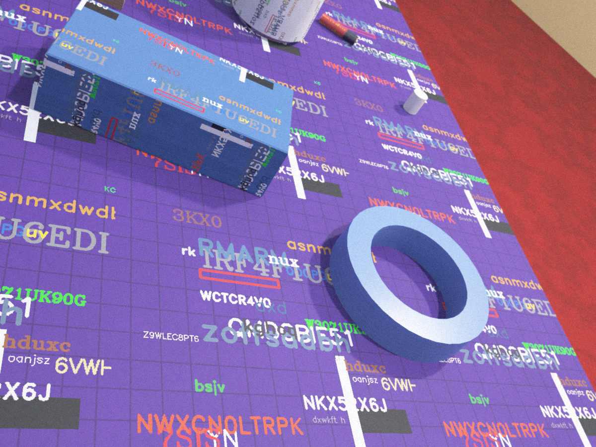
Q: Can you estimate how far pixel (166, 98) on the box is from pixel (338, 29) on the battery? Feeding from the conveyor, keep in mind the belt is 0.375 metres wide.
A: Looks like 0.316 metres.
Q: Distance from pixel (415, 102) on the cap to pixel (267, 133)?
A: My estimate is 0.245 metres.
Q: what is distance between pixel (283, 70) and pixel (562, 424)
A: They're about 0.357 metres apart.
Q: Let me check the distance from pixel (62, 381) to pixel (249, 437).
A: Roughly 0.092 metres in a straight line.
